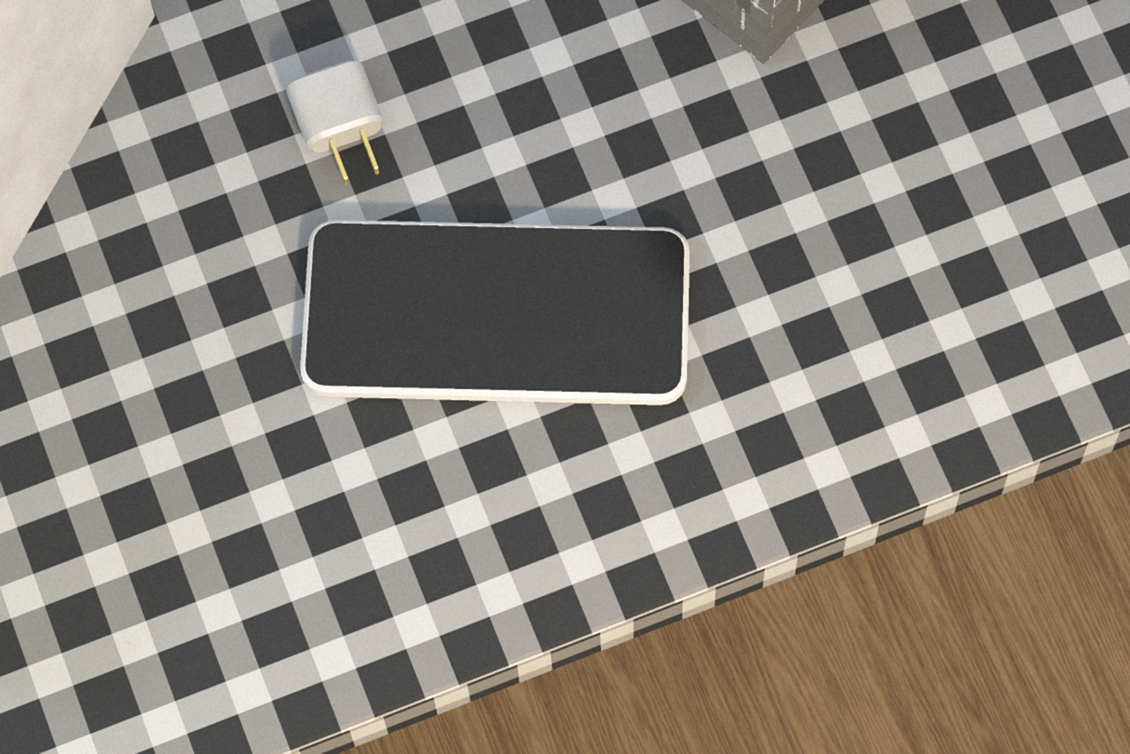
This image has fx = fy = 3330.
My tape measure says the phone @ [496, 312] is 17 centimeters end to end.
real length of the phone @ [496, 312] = 17 centimeters.
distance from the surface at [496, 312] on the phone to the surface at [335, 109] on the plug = 12 centimeters.
